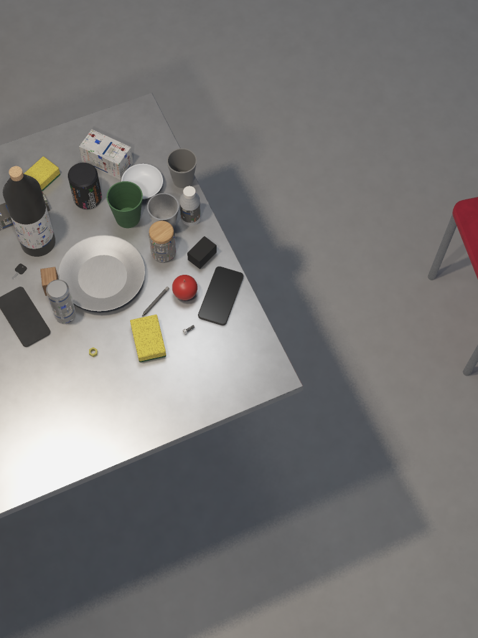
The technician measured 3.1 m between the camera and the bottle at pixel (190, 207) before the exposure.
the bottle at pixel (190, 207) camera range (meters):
3.1
